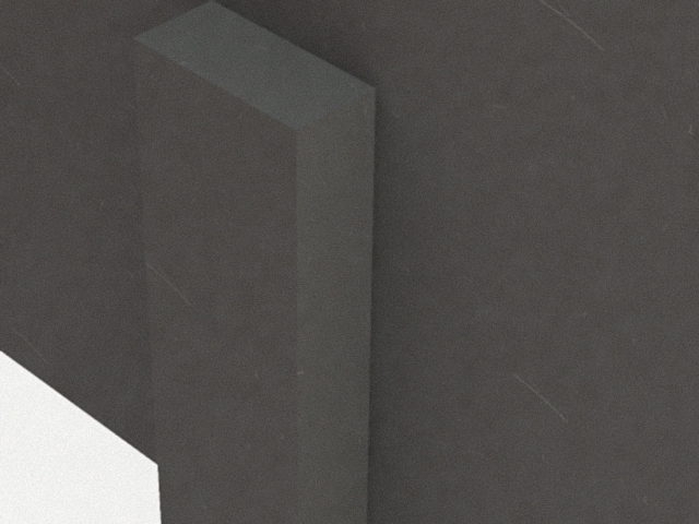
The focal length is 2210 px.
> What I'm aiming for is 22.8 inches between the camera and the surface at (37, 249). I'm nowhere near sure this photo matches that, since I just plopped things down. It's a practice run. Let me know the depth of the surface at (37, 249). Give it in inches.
25.6
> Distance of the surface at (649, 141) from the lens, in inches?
17.6
